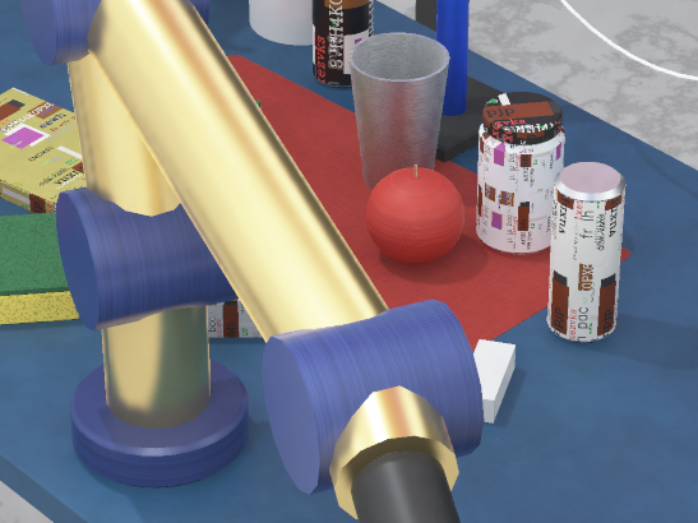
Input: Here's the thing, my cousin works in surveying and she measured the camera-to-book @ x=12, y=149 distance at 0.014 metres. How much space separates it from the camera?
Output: That 0.014 metres doesn't fit this picture. I'd estimate 2.22 metres.
